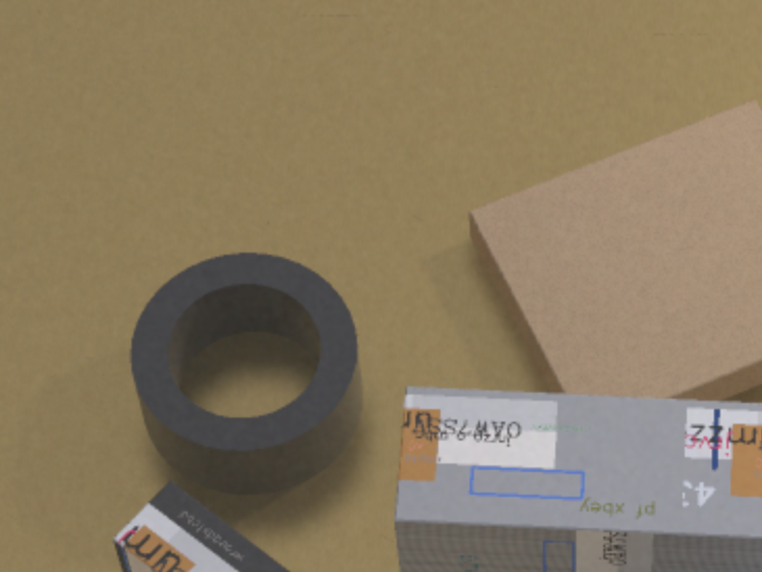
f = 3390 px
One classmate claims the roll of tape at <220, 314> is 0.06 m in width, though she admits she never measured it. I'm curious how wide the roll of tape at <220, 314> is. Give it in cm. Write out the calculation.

Depth ≈ 167.4 cm
Endpoints: (136, 387), (357, 360)
Apparent span = √((357 - 136)² + (387 - 360)²) = 223 px
Physical span = depth · apparent span / focal length = 167.4 · 223 / 3390 = 11.0 cm
